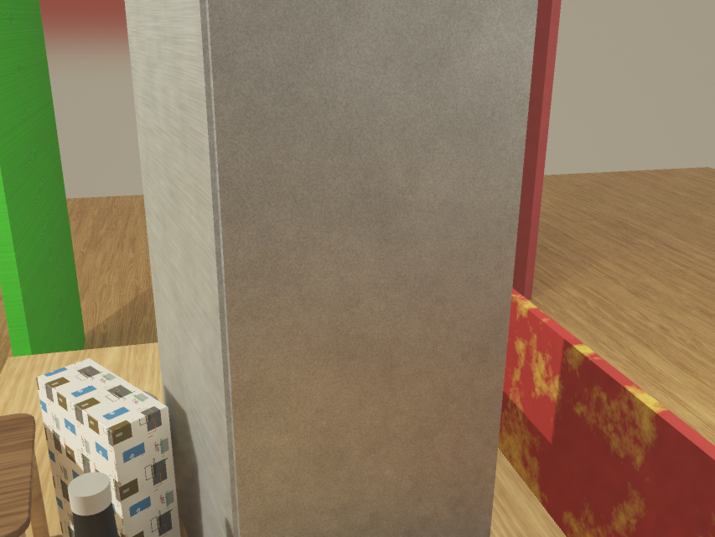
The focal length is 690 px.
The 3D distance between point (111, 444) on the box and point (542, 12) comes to 2664 mm.
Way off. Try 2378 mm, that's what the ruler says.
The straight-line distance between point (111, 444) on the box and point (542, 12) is 2378 mm.
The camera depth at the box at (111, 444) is 575 mm.
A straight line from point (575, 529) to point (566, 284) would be 2146 mm long.
